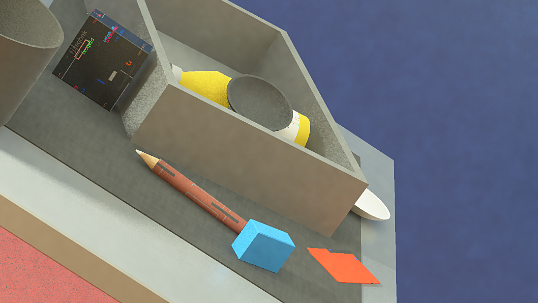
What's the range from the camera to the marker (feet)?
5.8 ft
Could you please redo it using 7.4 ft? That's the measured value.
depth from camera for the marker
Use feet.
7.4 ft
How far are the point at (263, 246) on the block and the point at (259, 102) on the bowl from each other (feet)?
1.1 ft
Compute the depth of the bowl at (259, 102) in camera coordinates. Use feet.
8.2 ft
